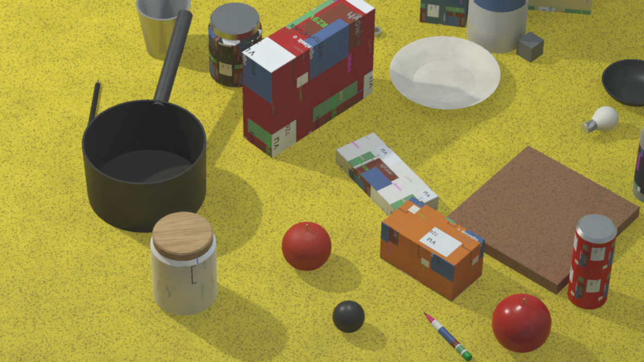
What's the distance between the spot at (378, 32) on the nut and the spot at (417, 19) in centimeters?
about 7 cm
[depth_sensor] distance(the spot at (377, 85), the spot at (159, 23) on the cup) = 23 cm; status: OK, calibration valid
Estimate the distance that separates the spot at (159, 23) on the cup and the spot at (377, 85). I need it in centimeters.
23 cm
